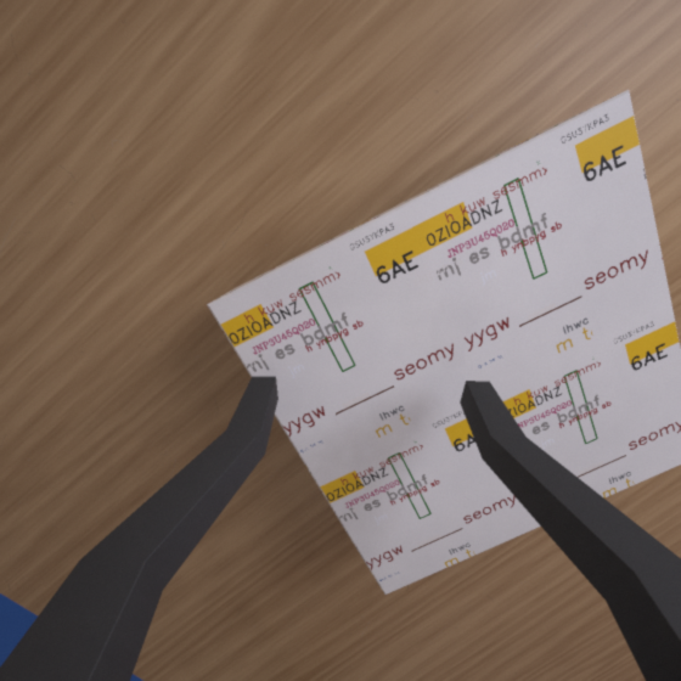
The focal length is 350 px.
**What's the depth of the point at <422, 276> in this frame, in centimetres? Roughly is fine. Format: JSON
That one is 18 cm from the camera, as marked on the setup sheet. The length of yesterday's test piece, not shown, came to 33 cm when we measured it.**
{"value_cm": 18}

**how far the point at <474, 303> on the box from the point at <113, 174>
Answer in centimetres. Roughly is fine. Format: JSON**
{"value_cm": 23}

